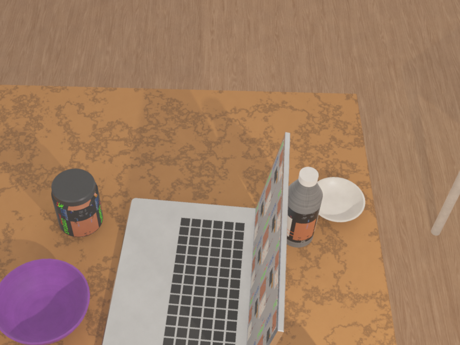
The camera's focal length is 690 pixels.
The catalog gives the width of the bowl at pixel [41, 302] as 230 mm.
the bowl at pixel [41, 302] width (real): 230 mm
